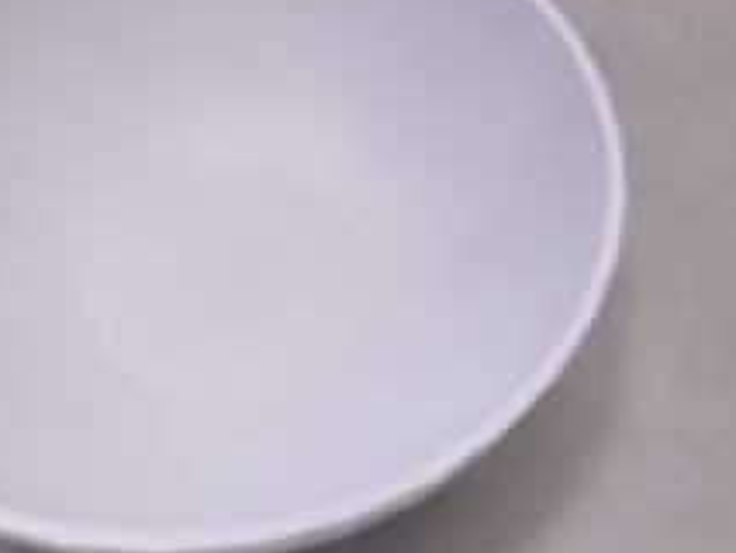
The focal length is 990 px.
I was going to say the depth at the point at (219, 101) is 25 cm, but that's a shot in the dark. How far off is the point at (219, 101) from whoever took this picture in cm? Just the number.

28.8

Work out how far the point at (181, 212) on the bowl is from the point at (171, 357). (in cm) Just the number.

4.4

